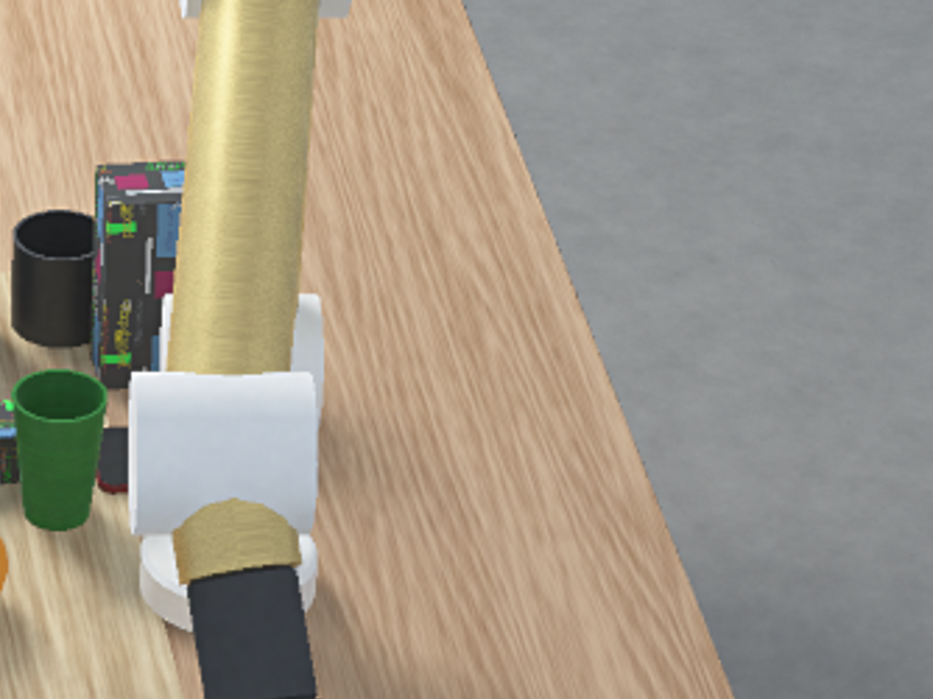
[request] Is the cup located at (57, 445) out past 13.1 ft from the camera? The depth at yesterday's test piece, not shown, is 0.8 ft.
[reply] no
